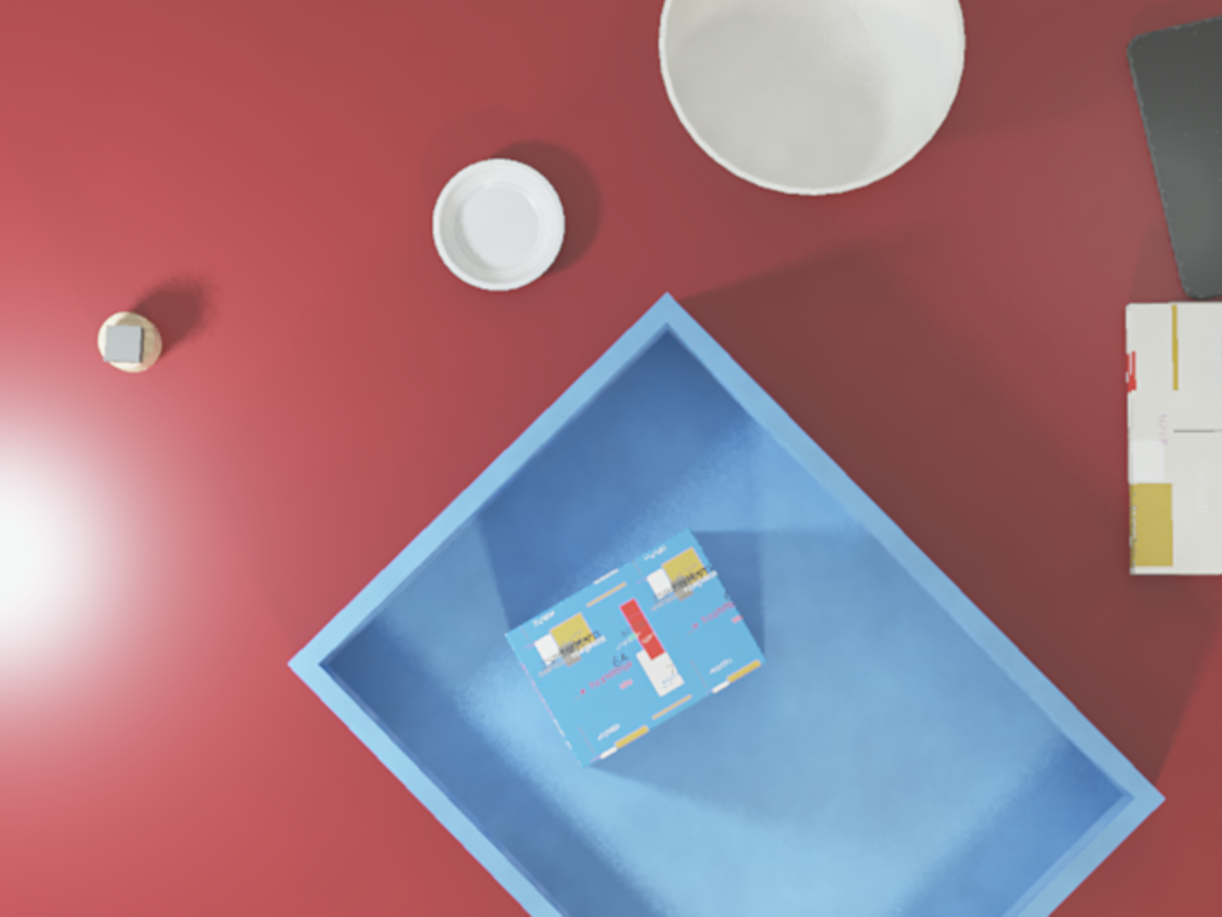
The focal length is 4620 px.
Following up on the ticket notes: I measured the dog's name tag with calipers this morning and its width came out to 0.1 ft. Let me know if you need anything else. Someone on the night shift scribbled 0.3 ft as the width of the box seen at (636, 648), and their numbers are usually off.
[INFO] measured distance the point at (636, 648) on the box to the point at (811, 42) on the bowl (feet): 1.2
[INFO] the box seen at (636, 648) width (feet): 0.4
